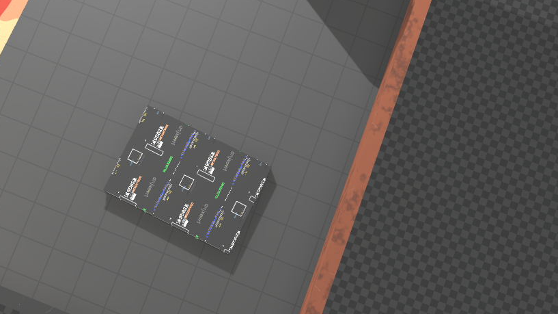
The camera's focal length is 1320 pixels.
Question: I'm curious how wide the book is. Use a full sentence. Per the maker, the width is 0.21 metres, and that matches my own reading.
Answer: The width of the book is 0.21 metres.

